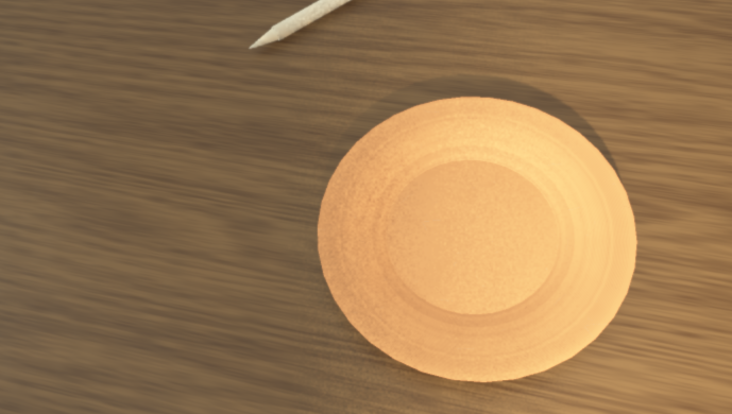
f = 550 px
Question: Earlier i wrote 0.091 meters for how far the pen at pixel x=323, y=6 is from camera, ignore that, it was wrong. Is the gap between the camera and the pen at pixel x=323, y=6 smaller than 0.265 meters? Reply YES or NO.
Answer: NO

